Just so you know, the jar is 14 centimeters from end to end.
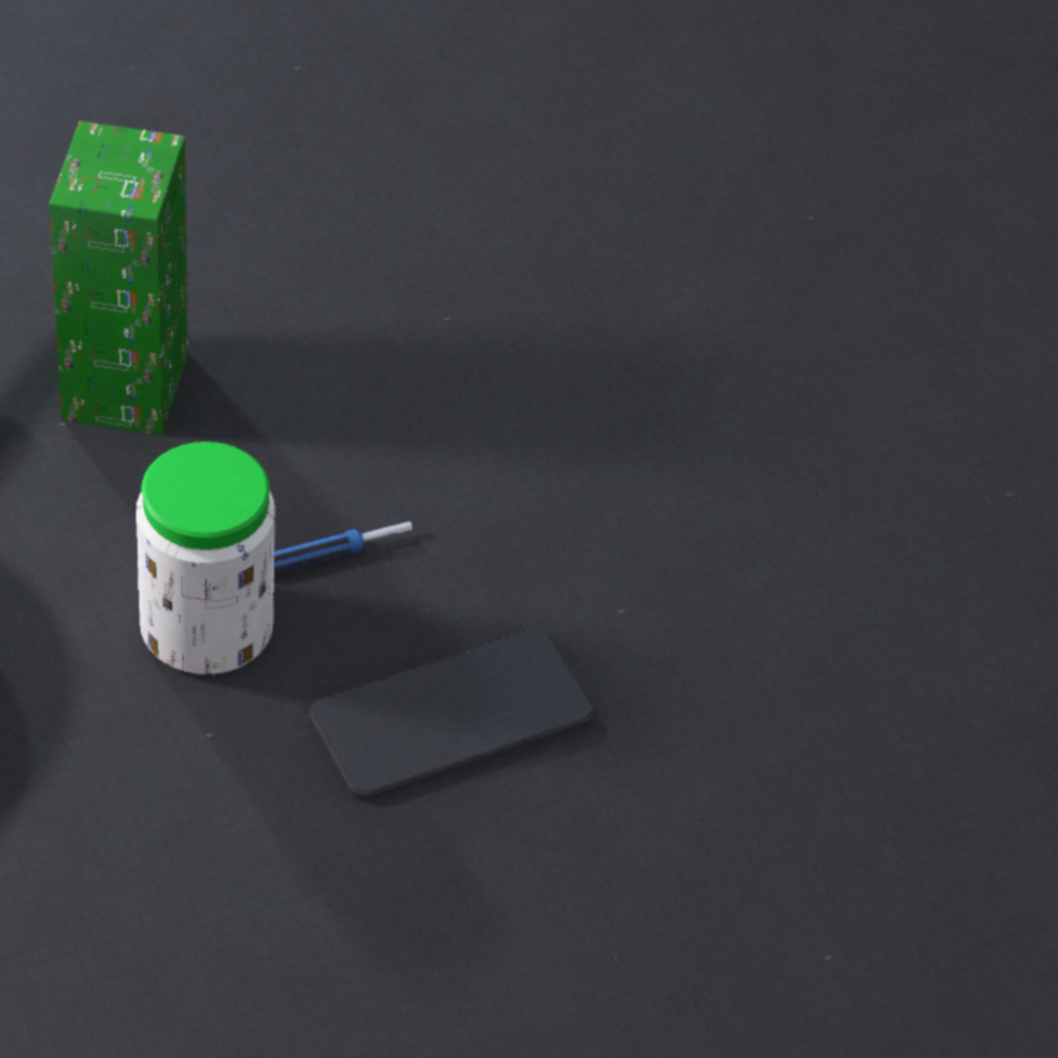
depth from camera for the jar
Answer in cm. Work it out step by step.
True size = 14.0 cm (from the question)
Edge pixels: (206, 442), (206, 673)
Apparent size = 673 - 442 = 231 px
Focal length: about 3200 px
Distance from the camera = focal length * true size / apparent size = 3200 * 14.0 / 231 = 193.9 cm
